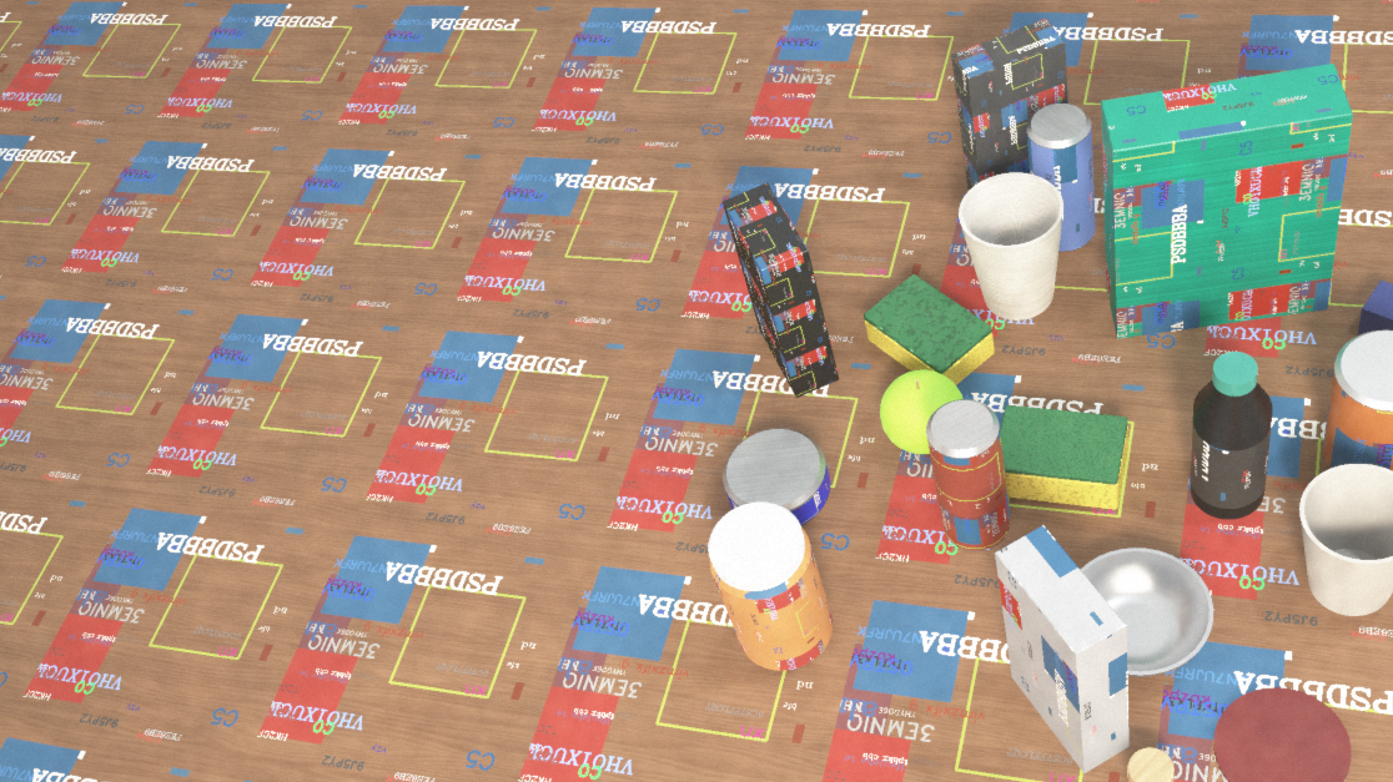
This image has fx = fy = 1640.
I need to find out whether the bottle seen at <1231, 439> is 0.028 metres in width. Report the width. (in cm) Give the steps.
Distance ≈ 118.2 cm
Endpoints: (1192, 433), (1270, 438)
Apparent size = √((1270 - 1192)² + (438 - 433)²) = 78 px
Actual size = distance · apparent size / focal length = 118.2 · 78 / 1640 = 5.6 cm
